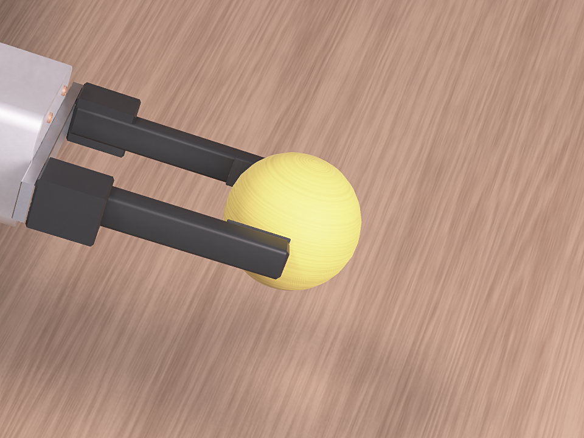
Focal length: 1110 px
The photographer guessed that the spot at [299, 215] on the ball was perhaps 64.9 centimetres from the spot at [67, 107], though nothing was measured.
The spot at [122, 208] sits 48.1 centimetres from the camera.
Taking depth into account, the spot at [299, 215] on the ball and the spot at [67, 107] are 12.9 centimetres apart.
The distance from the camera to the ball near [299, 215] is 50.3 centimetres.
